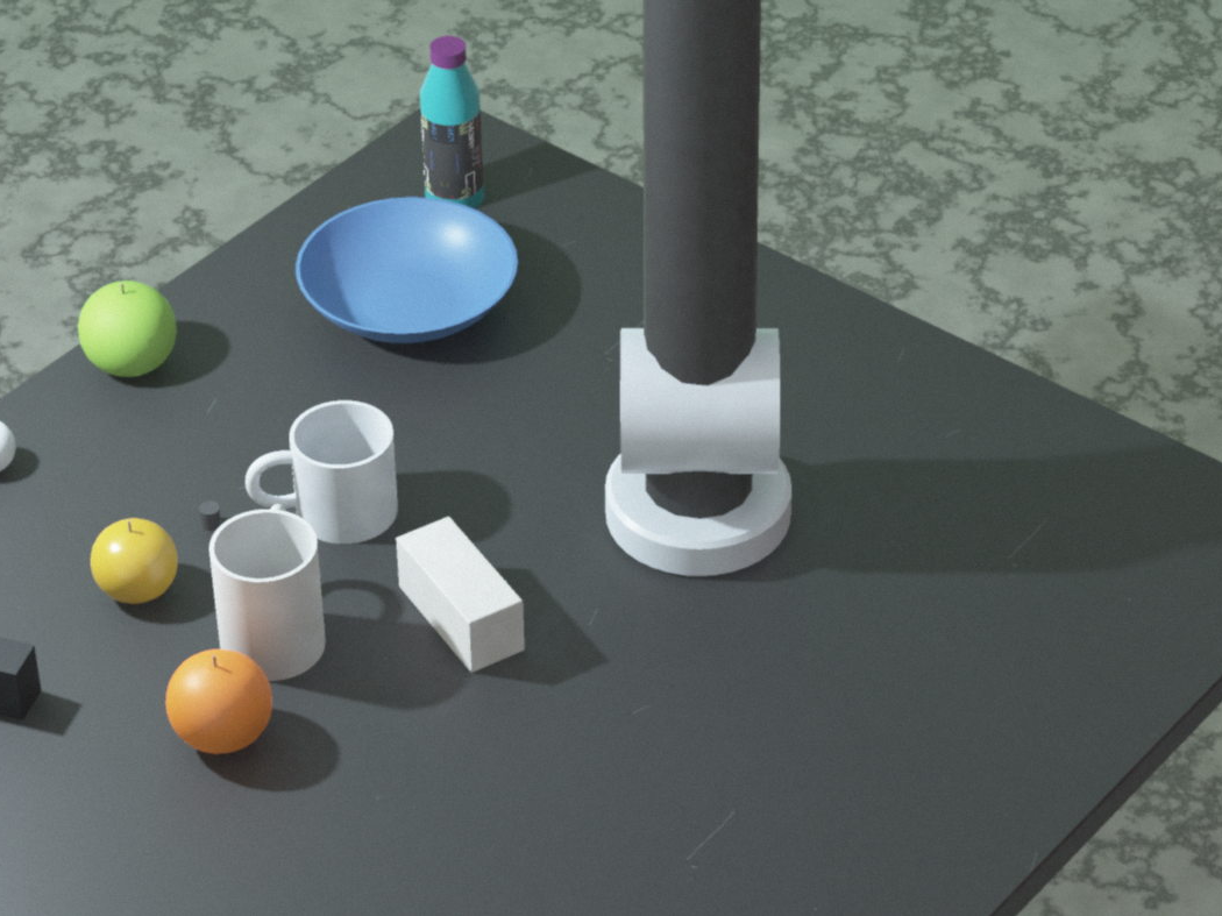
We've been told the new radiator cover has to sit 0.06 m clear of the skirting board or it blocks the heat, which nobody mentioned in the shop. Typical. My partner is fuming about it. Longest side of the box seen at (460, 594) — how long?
roughly 0.12 m
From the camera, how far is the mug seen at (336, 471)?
roughly 2.67 m
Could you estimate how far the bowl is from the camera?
roughly 2.97 m
